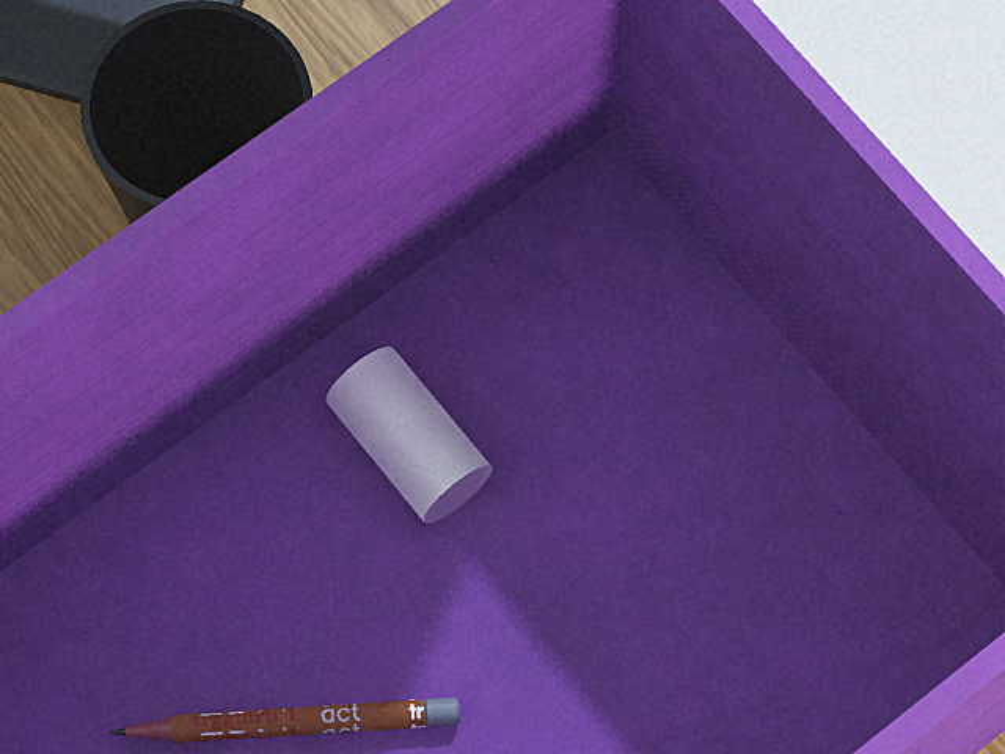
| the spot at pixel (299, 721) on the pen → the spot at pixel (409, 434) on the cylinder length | 4in |
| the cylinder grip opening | 1.1in |
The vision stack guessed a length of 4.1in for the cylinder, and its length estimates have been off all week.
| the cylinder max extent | 2.3in |
